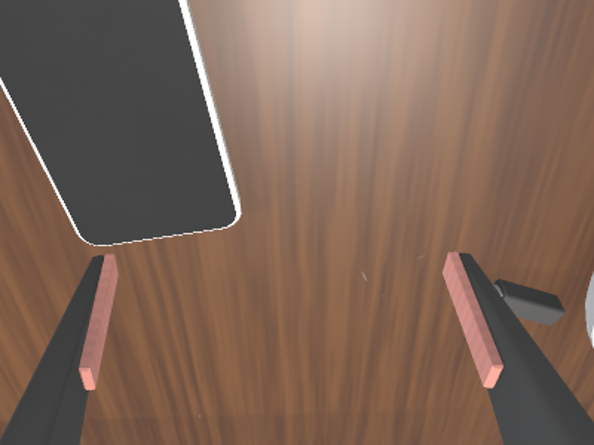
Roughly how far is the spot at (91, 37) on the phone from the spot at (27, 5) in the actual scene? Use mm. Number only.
22

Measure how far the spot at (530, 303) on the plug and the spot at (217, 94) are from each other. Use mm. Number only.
179

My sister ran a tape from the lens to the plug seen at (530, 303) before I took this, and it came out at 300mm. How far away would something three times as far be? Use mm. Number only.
900

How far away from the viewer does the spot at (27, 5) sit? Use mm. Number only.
181

